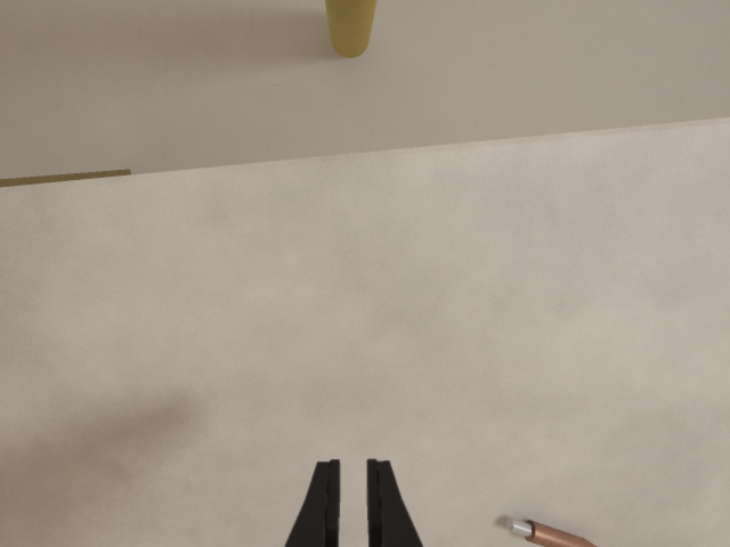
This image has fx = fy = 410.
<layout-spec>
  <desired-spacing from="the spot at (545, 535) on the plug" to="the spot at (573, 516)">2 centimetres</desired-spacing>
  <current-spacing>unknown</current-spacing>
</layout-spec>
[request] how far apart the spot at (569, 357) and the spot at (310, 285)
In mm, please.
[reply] approximately 110 mm
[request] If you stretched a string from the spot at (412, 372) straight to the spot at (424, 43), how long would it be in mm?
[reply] approximately 983 mm
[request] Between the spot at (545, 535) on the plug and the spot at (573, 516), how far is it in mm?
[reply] approximately 18 mm
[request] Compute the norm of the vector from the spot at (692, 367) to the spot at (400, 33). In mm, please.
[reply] approximately 978 mm
